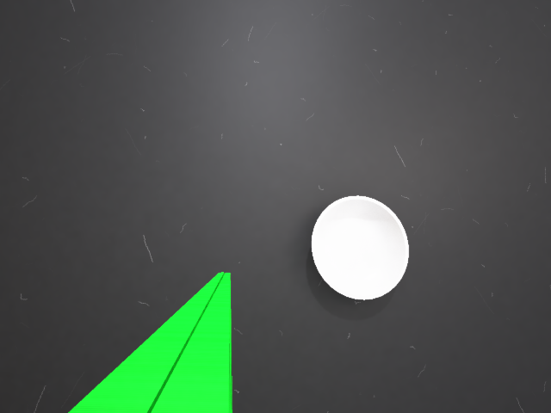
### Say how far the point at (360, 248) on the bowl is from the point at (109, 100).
Taking depth into account, the point at (360, 248) on the bowl and the point at (109, 100) are 27.6 centimeters apart.

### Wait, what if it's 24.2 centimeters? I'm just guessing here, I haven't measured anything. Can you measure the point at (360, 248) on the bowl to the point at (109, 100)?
Straight-line distance, the point at (360, 248) on the bowl to the point at (109, 100): 27.6 centimeters.

